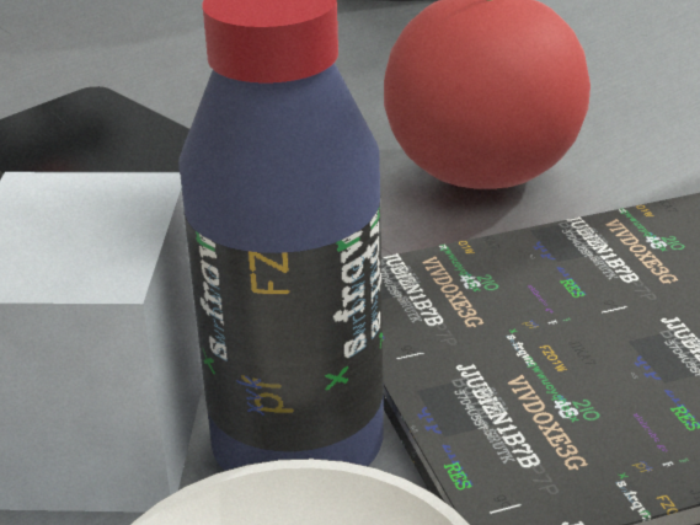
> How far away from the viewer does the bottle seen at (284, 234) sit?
28 cm.
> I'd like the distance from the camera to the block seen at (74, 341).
29 cm.
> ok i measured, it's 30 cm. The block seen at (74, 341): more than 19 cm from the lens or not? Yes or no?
Yes.
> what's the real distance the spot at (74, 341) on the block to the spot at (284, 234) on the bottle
5.9 cm.
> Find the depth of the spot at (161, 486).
32.5 cm.
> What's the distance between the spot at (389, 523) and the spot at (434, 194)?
18.9 cm.
